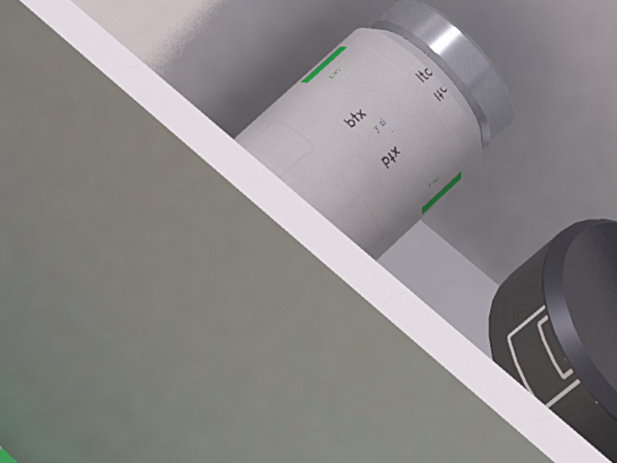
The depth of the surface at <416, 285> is 43 inches.
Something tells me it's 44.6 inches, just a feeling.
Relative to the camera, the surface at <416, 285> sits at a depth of 43 inches.
